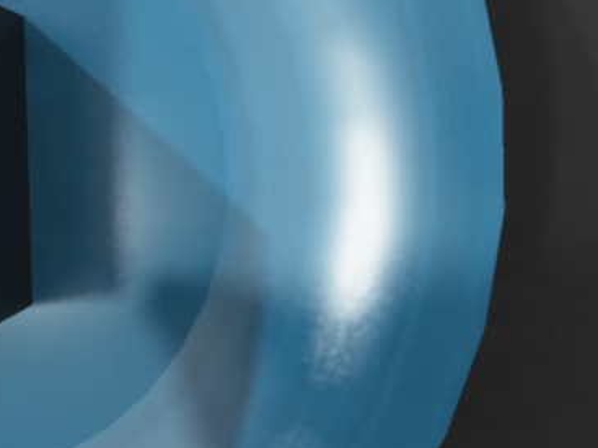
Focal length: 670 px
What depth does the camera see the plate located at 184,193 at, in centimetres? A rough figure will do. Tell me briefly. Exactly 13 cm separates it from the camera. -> 13 cm from the camera.
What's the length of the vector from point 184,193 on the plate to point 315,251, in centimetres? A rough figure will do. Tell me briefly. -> 3 cm
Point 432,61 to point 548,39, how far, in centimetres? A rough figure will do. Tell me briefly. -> It comes to 3 cm.
